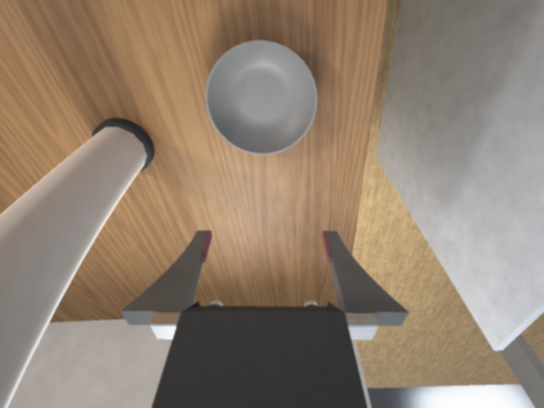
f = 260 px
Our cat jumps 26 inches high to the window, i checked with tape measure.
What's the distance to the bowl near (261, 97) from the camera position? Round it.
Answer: roughly 15 inches
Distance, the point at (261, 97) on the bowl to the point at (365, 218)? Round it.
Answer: roughly 59 inches
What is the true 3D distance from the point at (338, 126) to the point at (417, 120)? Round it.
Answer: roughly 28 inches
